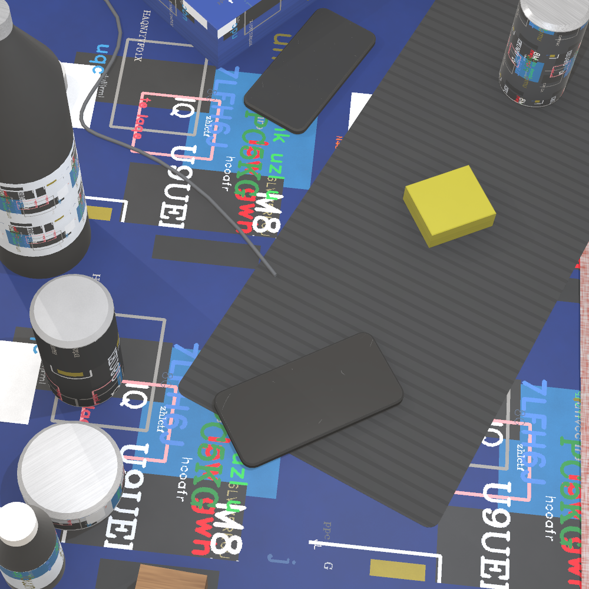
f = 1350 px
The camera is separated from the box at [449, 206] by 123.4 centimeters.
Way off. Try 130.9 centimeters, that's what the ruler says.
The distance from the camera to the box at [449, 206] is 130.9 centimeters.
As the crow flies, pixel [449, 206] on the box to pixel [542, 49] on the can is 17.9 centimeters.
